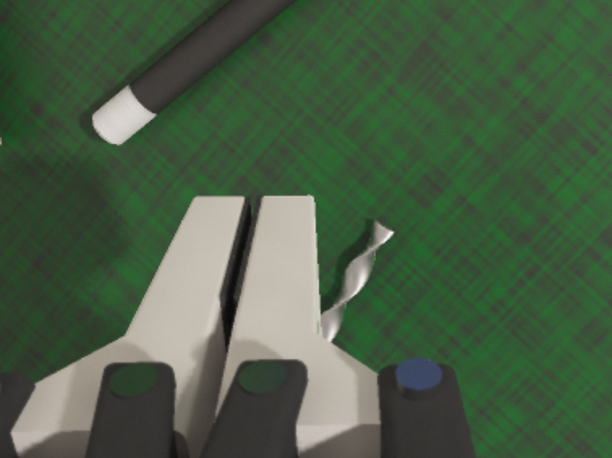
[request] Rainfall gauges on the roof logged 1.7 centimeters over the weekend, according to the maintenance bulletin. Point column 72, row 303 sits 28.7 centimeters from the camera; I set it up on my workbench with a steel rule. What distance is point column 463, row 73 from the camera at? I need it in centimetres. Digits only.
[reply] 24.3
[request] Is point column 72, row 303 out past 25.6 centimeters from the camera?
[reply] Yes.
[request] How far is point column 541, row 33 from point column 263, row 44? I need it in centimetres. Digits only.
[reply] 8.6
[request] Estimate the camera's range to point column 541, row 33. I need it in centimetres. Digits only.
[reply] 23.6
